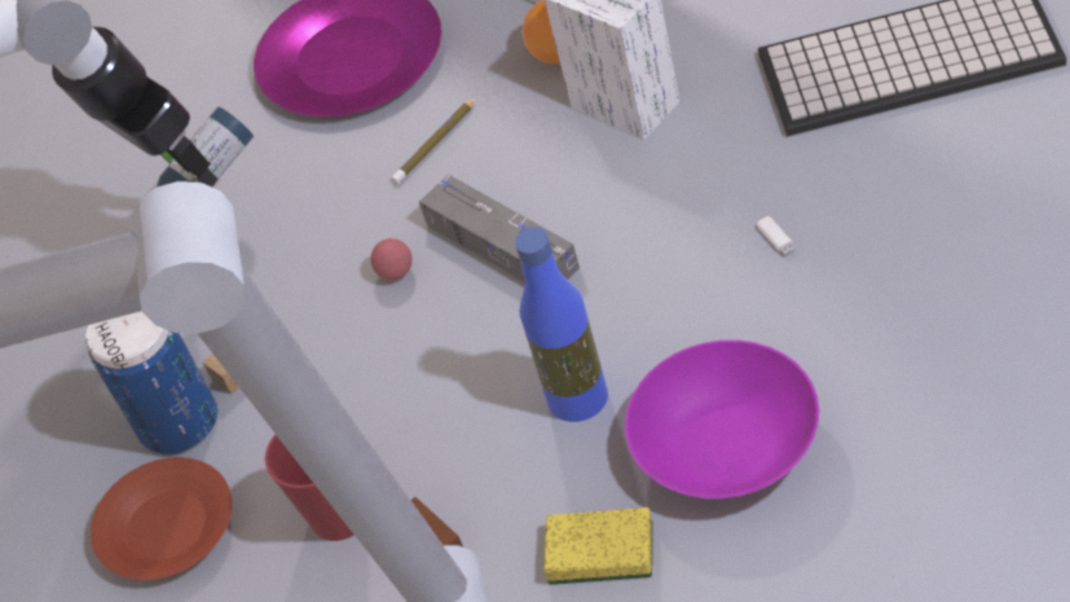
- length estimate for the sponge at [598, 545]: 0.1 m
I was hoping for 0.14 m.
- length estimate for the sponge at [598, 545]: 0.1 m
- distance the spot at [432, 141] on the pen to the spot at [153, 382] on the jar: 0.45 m
